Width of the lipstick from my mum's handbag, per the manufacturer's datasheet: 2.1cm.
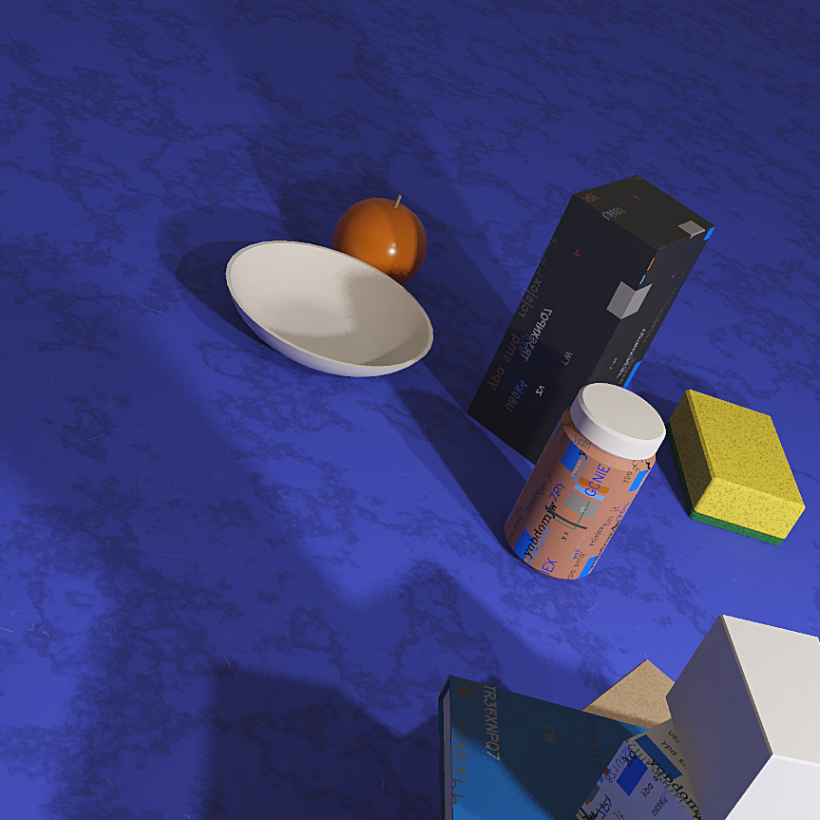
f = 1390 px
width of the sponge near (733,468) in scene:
9.7cm
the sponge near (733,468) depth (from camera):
95.2cm
